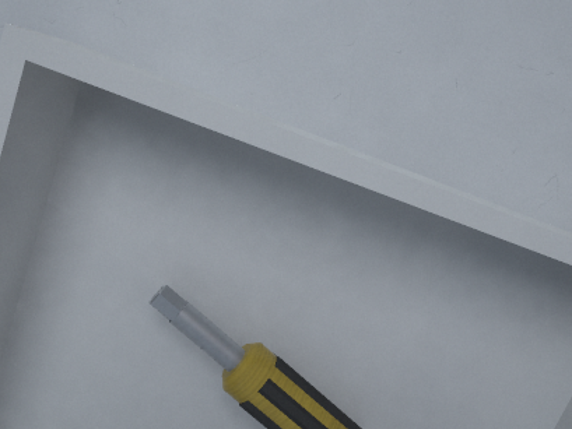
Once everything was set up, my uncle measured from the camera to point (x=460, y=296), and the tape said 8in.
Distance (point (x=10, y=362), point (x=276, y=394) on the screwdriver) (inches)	4
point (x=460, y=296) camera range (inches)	8
